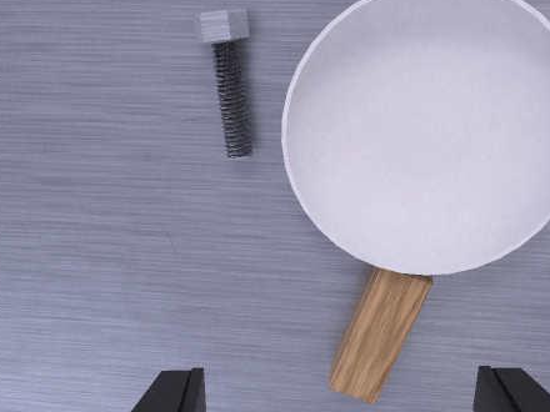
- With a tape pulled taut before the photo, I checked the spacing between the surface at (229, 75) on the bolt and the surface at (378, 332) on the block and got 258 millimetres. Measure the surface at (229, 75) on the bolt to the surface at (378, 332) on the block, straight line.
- Measured in 3D, the distance from the surface at (229, 75) on the bolt to the surface at (378, 332) on the block is 258 millimetres.
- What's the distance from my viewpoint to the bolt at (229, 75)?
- The camera is separated from the bolt at (229, 75) by 476 millimetres.
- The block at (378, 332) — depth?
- Measured from the camera, the block at (378, 332) is 511 millimetres away.
